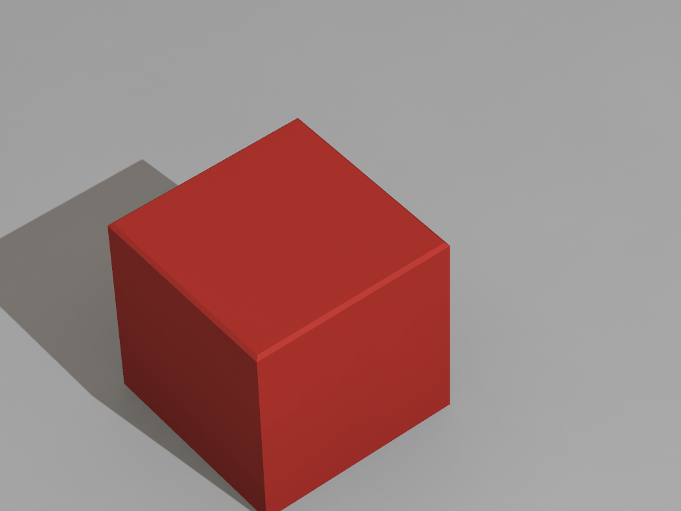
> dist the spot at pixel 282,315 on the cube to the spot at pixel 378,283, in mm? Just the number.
22
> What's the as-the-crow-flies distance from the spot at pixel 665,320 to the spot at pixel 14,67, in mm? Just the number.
178
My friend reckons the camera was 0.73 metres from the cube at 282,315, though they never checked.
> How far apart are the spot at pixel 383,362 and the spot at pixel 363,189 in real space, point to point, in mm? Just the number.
37
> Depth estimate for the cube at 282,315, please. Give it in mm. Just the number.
674
